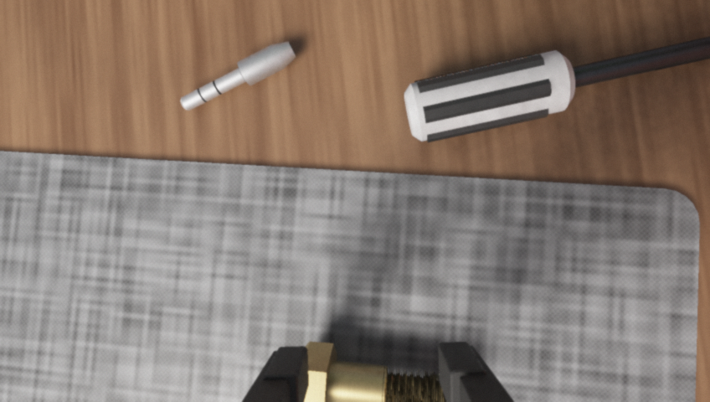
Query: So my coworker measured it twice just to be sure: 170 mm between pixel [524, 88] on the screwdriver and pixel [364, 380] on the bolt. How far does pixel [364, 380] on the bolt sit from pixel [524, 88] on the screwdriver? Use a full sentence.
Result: The vector from pixel [524, 88] on the screwdriver to pixel [364, 380] on the bolt has a length of 170 mm.
